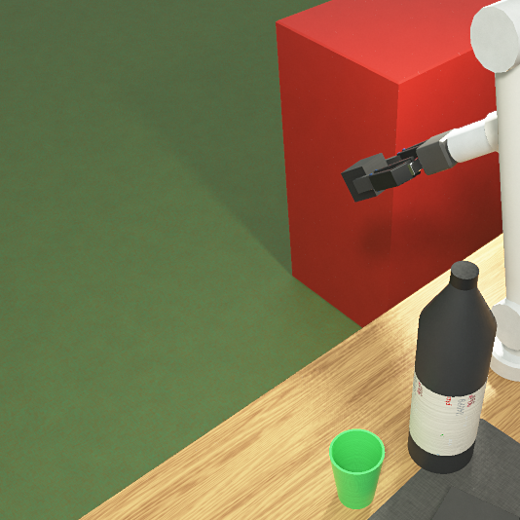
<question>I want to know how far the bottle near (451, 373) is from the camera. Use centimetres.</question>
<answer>88.3</answer>
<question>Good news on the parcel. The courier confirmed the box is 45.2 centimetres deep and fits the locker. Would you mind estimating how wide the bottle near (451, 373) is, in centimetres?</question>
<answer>8.3</answer>
